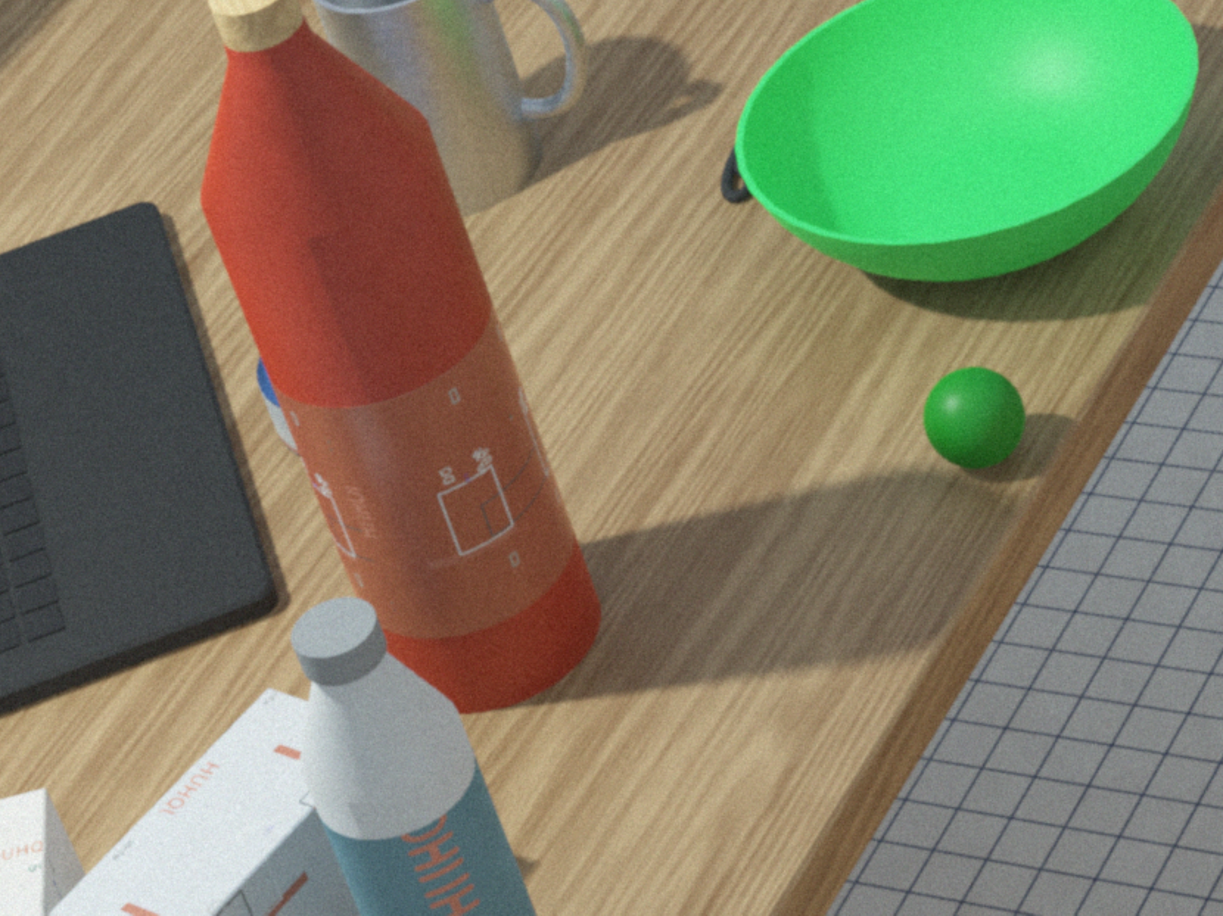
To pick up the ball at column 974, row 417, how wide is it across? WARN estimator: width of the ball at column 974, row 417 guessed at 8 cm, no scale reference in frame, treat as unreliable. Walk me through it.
Depth ≈ 180.4 cm
Endpoints: (924, 417), (1024, 417)
Span in pixels = 1024 − 924 = 100 px
Focal length ≈ 4660 px
Real span = depth × span in pixels ÷ focal length = 180.4 × 100 ÷ 4660 = 3.9 cm
